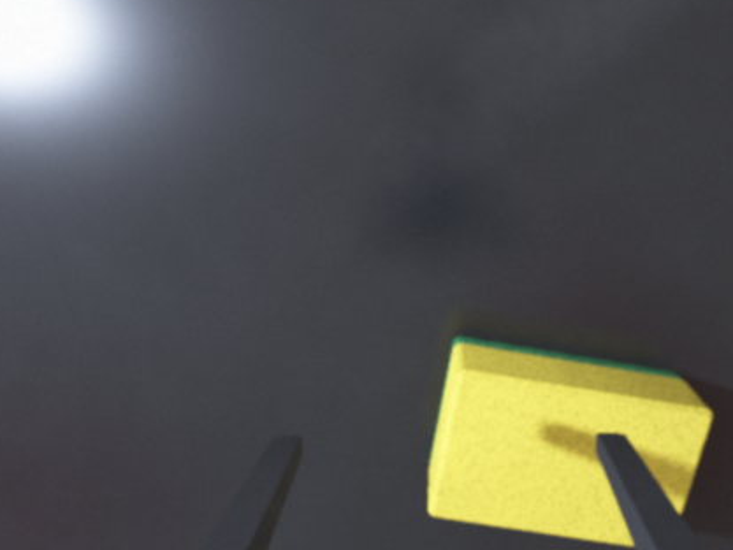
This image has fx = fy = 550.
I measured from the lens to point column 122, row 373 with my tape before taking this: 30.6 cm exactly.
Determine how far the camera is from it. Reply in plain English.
Using the given value, 30.6 cm.
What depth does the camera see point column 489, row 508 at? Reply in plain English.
It's 26 cm away.
